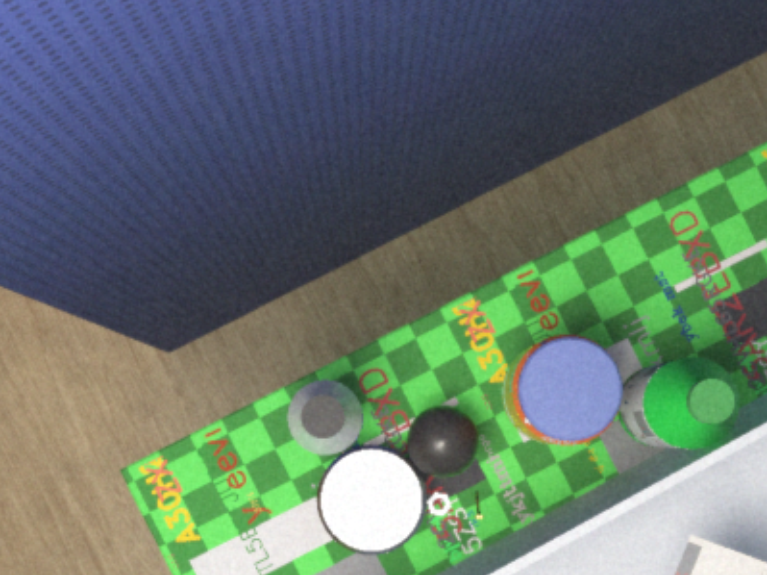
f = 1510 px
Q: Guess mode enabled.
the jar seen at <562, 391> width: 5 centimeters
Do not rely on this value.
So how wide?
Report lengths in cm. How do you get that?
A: Depth: about 110.8 cm
Edges: (502, 390), (621, 390)
Span in the image = 621 - 502 = 119 px
Physical span = depth * span in the image / focal length = 110.8 * 119 / 1510 = 8.7 cm
